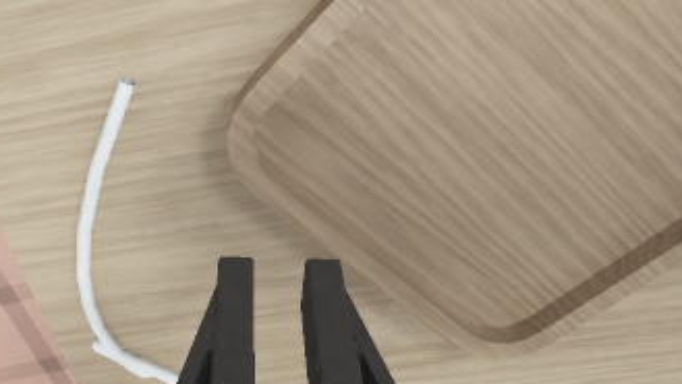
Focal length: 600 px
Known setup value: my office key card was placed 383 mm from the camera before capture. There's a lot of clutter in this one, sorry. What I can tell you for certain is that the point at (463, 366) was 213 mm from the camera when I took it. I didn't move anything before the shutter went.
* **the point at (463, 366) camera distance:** 213 mm
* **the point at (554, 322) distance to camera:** 192 mm
